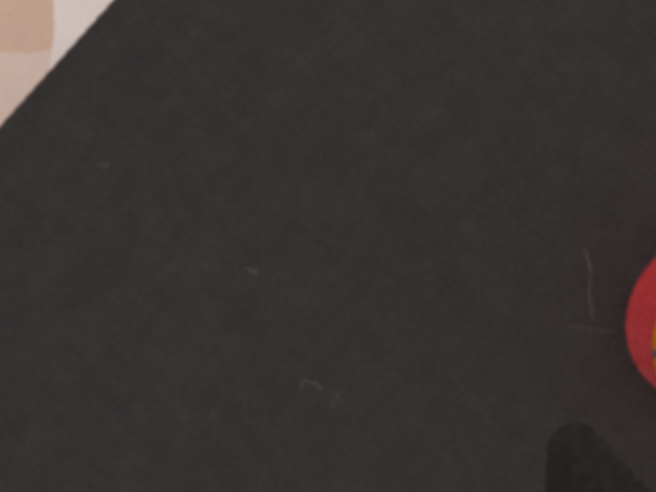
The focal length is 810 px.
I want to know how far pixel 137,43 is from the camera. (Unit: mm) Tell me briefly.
I'd estimate 201 millimeters.
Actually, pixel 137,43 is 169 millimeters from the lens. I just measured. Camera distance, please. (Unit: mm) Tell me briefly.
It's 169 millimeters away.
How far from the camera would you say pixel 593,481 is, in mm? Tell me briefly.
Depth: 89 millimeters.
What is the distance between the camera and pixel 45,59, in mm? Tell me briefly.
169 millimeters.
